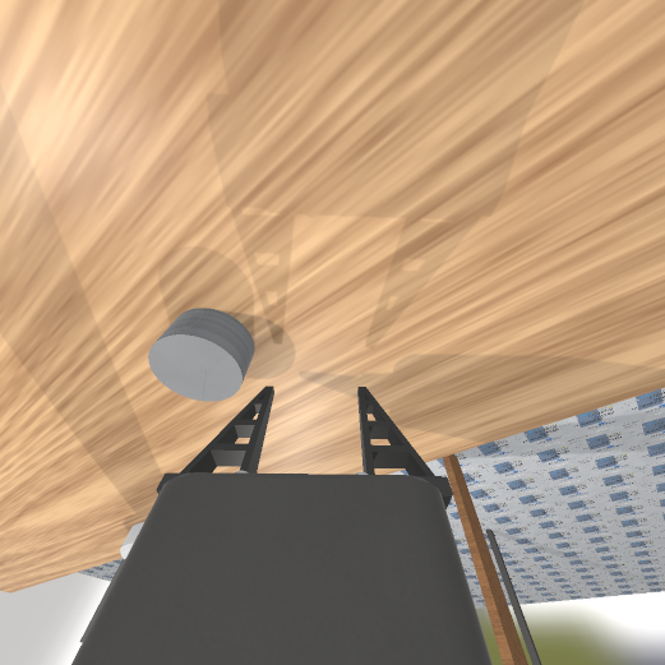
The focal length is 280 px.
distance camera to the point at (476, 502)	172 cm
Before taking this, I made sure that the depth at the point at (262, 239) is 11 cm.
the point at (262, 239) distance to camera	11 cm
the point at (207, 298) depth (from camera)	13 cm
